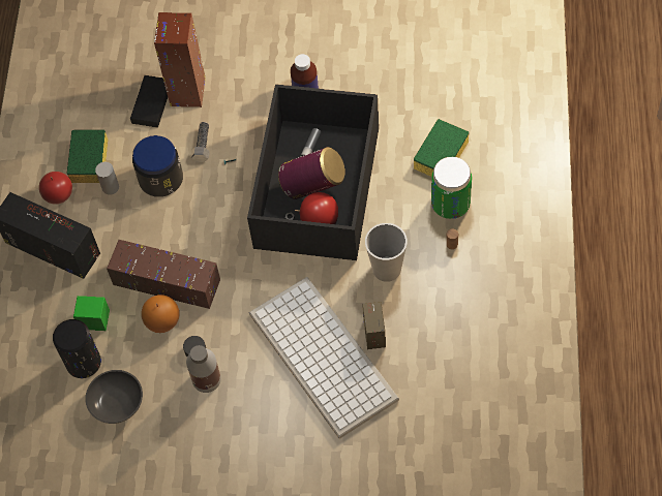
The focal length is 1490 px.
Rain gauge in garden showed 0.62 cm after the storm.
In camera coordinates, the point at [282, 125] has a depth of 298 cm.
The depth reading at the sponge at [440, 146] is 290 cm.
